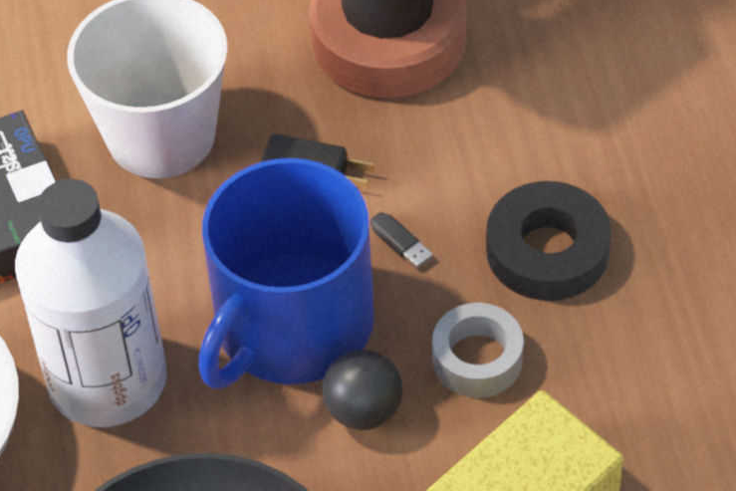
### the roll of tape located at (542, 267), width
Roughly 69 millimeters.

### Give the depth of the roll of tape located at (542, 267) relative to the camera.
The depth is 1248 millimeters.

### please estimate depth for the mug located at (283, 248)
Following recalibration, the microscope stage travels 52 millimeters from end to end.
1266 millimeters or so.

